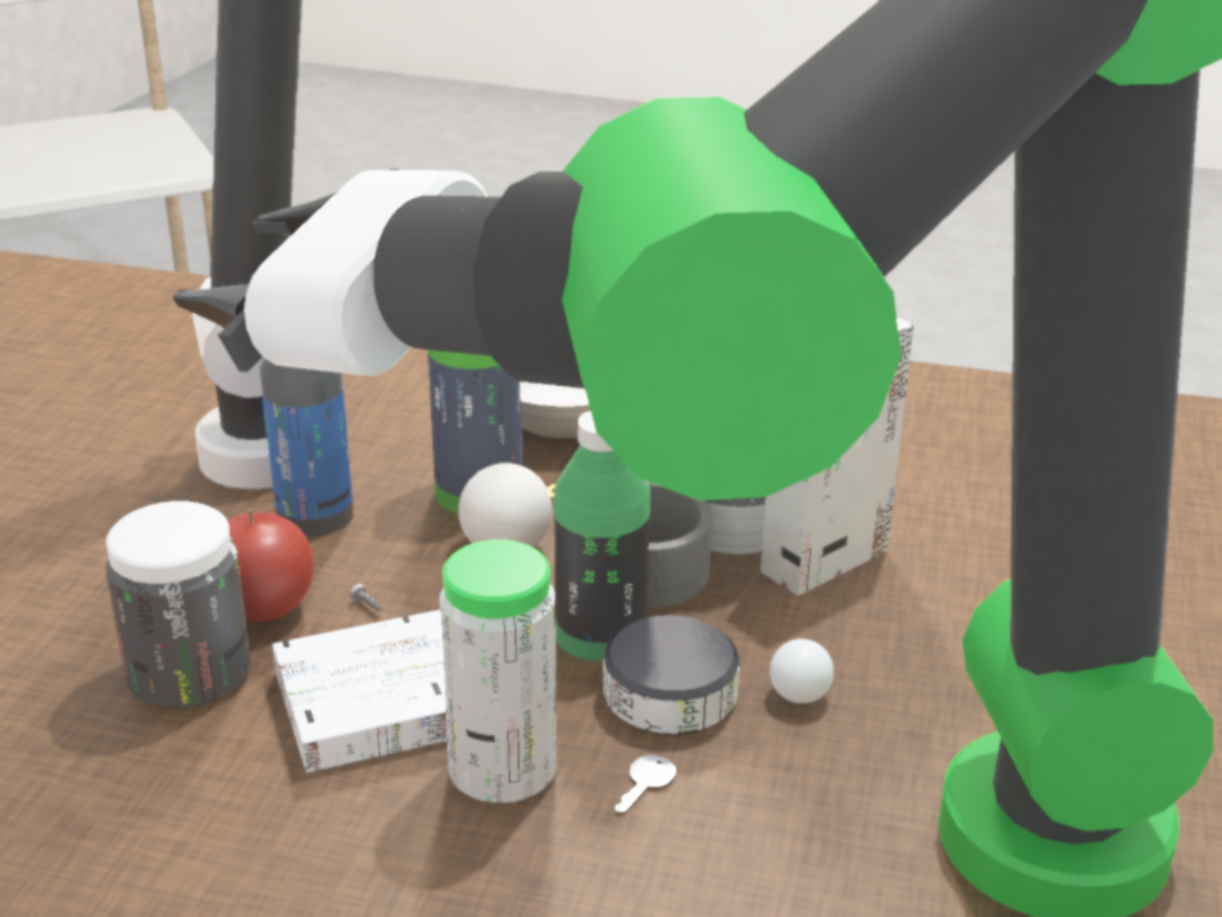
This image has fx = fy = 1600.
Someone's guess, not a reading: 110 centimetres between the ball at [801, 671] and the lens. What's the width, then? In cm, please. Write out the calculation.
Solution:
Distance from the camera ≈ 99.4 cm
Endpoints: (770, 671), (833, 671)
Apparent span = 833 - 770 = 63 px
True span = distance from the camera * apparent span / focal length = 99.4 * 63 / 1600 = 3.9 cm
